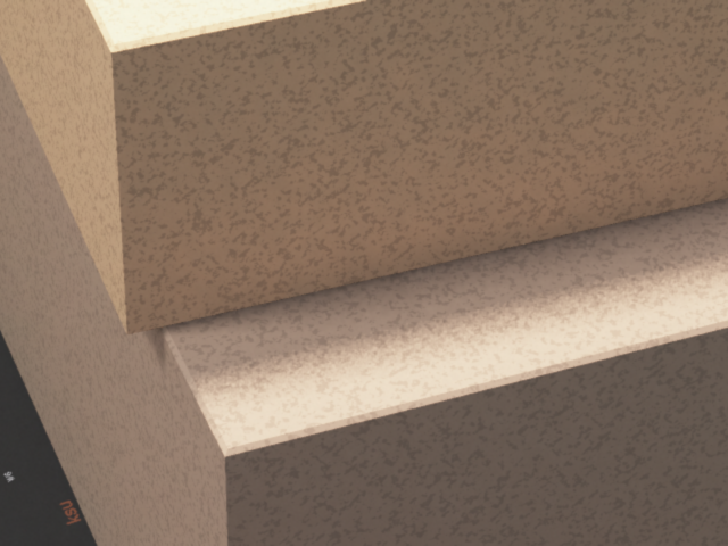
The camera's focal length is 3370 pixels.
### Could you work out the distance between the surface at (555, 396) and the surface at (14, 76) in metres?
0.117m.

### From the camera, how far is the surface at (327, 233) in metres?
0.542m.

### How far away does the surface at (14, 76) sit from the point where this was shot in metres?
0.589m.

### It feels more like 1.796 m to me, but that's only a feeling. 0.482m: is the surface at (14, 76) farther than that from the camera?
Yes.

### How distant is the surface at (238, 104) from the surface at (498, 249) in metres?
0.061m.

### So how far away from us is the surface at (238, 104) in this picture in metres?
0.519m.

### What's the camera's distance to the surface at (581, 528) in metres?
0.563m.

